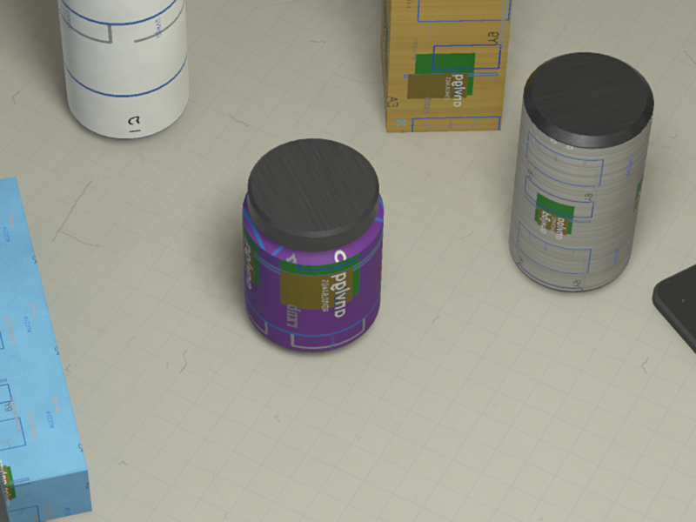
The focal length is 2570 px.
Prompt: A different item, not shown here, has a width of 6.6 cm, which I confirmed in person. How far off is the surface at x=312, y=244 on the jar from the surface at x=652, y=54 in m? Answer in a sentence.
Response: The distance is about 0.31 metres.

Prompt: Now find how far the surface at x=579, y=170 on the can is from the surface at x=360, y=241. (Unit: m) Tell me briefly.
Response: Around 0.12 metres, point to point.

